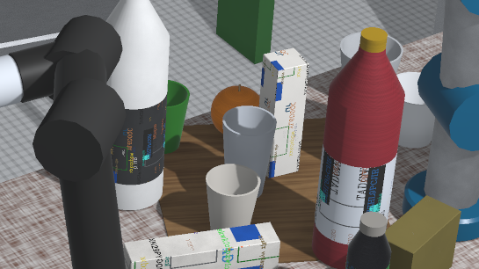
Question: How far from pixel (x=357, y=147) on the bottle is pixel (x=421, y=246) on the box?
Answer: 0.14m

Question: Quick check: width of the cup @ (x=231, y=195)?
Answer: 0.06m

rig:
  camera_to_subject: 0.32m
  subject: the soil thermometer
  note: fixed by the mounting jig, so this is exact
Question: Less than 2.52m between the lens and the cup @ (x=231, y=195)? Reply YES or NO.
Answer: YES

